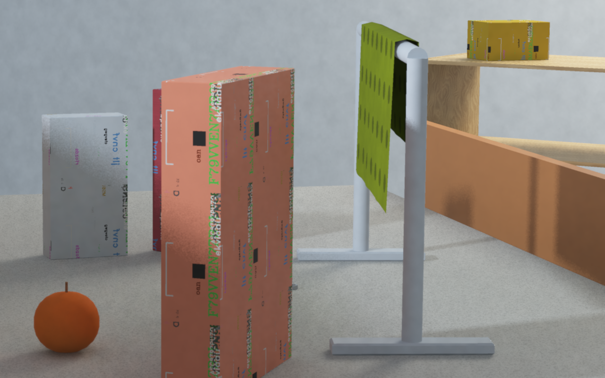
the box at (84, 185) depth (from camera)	2.3 m
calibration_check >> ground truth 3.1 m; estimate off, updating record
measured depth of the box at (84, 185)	3.1 m
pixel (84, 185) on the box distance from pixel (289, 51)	4.3 m
